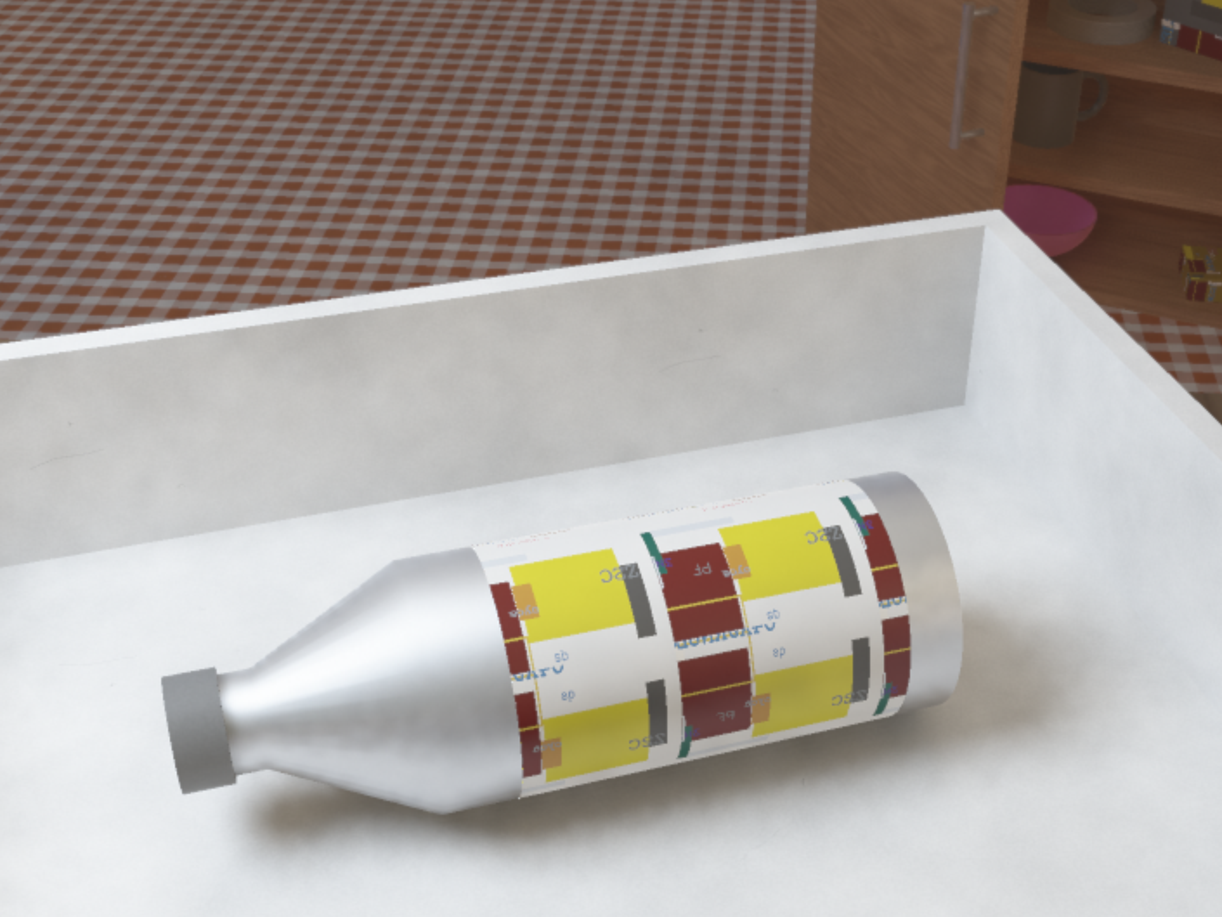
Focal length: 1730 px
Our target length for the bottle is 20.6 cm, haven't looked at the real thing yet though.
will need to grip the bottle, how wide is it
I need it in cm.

6.5 cm.

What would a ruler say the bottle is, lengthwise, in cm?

20.1 cm.

